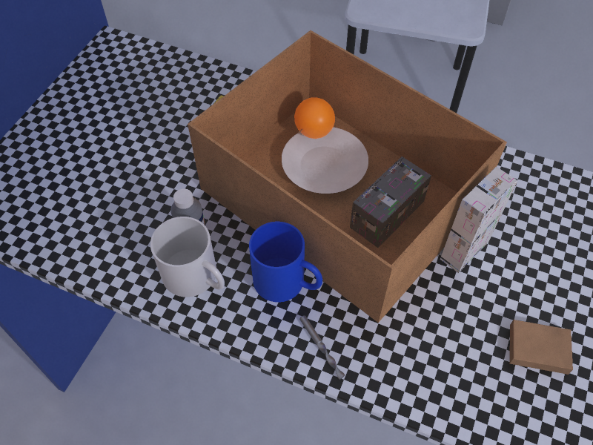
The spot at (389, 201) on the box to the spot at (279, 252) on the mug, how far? 198 mm
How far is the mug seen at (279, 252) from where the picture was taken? 1038 mm
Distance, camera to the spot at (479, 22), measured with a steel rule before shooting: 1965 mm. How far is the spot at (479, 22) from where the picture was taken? 1965 mm
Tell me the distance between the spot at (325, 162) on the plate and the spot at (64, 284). 500 mm
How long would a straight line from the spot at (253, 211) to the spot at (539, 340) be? 489 mm
